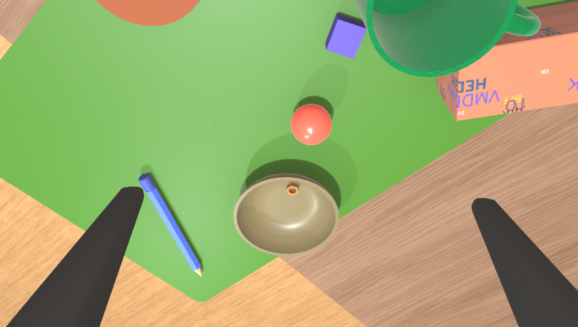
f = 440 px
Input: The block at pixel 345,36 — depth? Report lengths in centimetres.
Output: 30.7 cm.
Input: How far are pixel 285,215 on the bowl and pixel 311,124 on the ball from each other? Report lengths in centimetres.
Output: 12 cm.
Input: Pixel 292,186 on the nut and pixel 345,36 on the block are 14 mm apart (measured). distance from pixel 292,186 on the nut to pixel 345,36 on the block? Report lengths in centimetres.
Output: 14 mm can't be right. It looks like about 14.2 cm.
